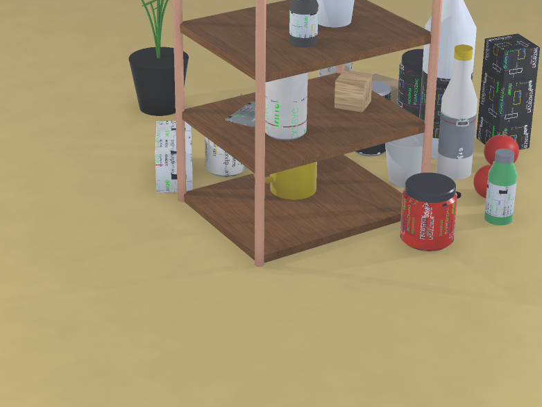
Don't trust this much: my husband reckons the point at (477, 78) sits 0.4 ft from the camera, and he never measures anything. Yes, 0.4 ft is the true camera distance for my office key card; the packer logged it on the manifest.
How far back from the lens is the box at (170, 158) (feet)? About 7.5 ft
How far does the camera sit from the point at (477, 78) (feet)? About 9.1 ft
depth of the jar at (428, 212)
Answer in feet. About 6.9 ft
